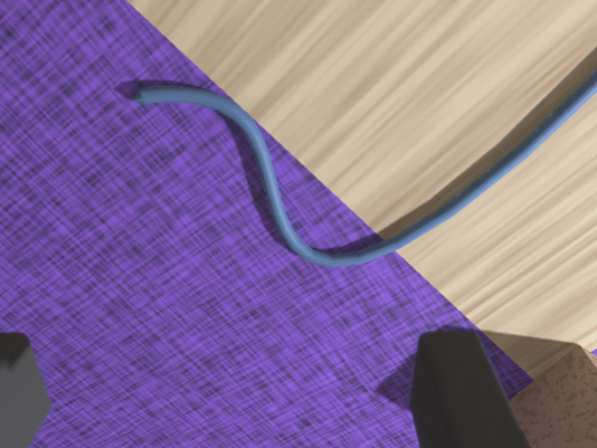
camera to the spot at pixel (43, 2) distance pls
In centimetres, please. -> 17.5 cm.
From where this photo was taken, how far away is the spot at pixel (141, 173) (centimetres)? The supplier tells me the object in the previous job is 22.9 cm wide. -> 20.4 cm.
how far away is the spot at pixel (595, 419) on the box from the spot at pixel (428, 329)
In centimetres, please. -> 8 cm.
